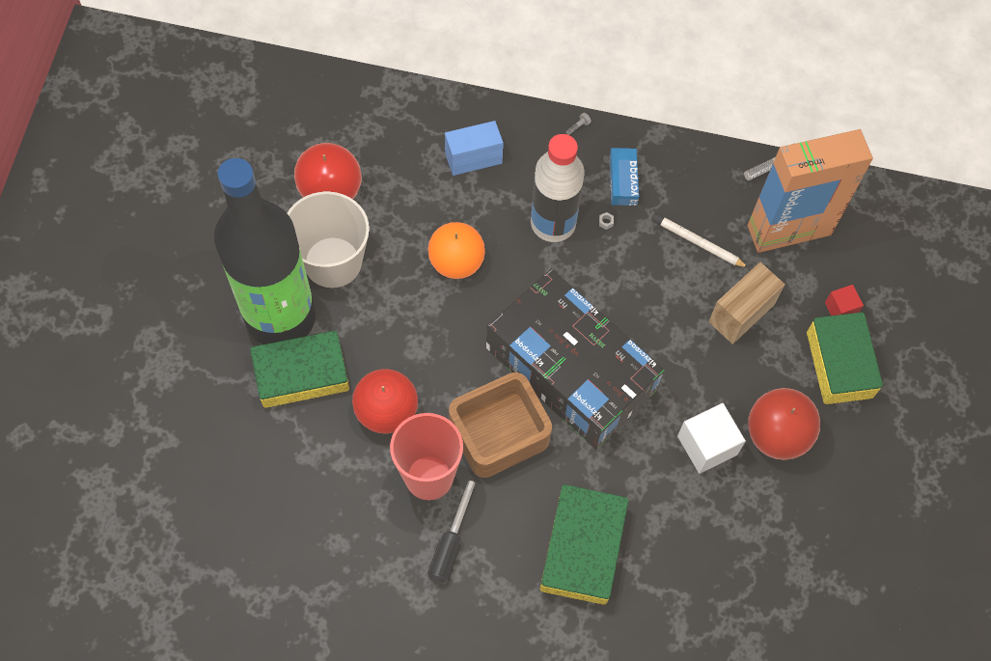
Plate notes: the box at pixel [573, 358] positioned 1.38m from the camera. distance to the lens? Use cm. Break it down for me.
Depth = 138.0 cm, as given
So the depth is 138.0 cm.
